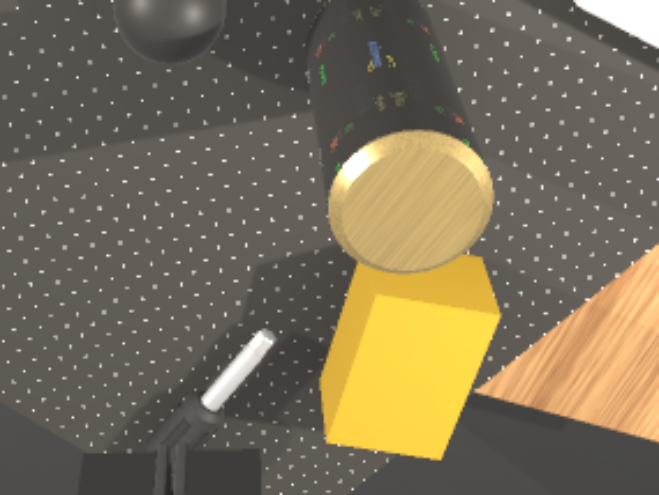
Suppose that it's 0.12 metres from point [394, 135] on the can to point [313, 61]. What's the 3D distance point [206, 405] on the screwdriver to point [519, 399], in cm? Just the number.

19.3

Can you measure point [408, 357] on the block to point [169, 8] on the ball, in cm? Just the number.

23

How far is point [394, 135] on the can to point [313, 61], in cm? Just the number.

12

